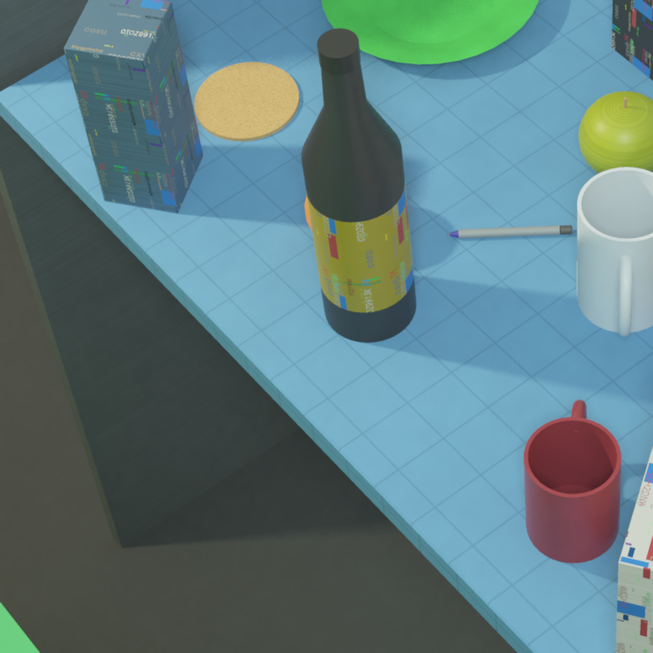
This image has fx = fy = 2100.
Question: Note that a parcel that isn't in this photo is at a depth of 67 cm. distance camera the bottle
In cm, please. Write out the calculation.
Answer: True size ~ 7.4 cm
Edge pixels: (306, 192), (404, 178)
Apparent size = sqrt((404 - 306)**2 + (192 - 178)**2) = 99 px
Distance from the camera = focal length * true size / apparent size = 2100 * 7.4 / 99 = 157.0 cm
